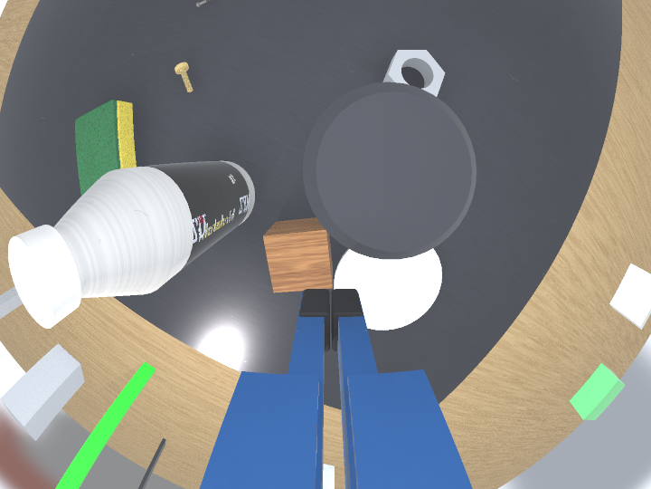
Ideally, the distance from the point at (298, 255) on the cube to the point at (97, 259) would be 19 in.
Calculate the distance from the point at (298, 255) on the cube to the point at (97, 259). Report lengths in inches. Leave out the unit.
4.9
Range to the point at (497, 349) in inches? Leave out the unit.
50.1
